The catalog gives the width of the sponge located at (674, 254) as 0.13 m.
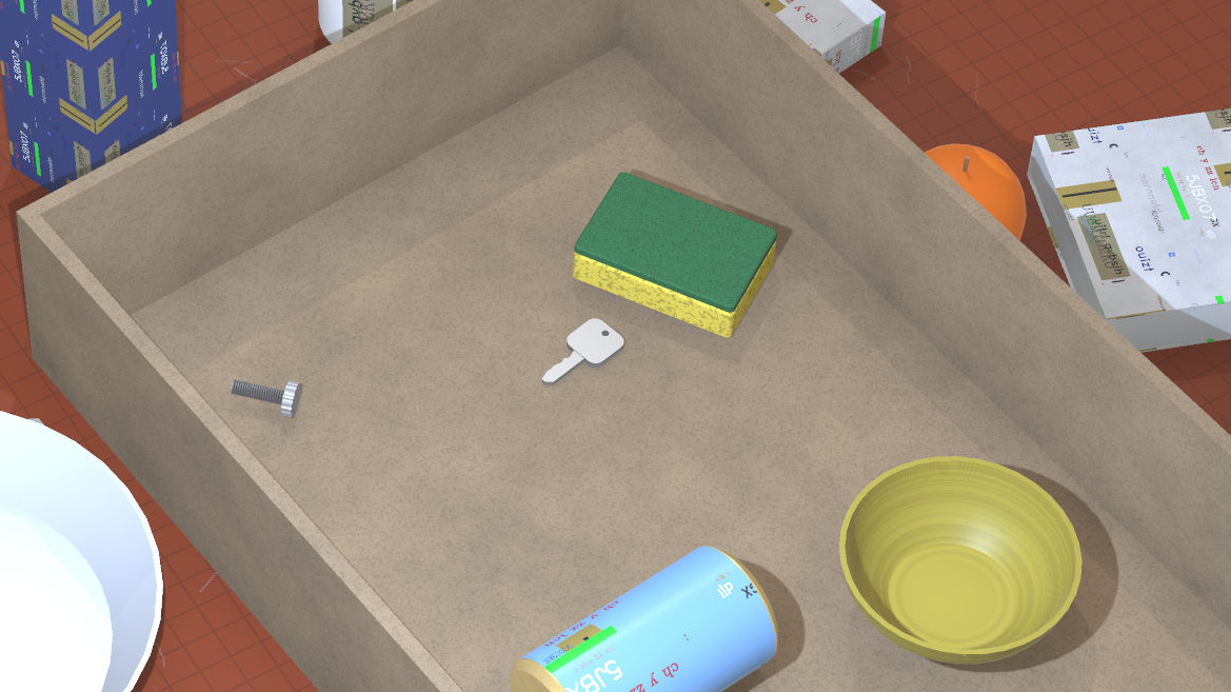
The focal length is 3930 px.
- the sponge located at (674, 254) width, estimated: 0.13 m
